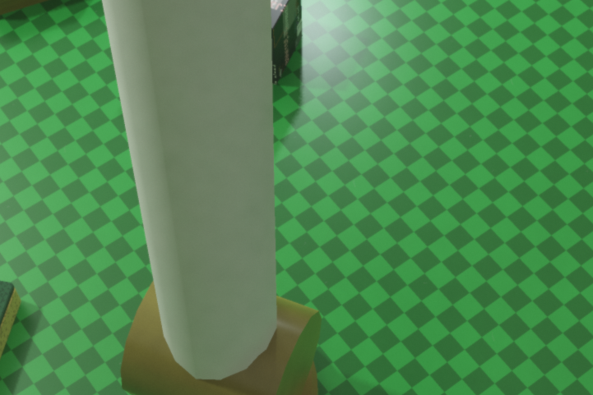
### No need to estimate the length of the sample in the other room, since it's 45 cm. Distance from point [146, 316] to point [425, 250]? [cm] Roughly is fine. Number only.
28

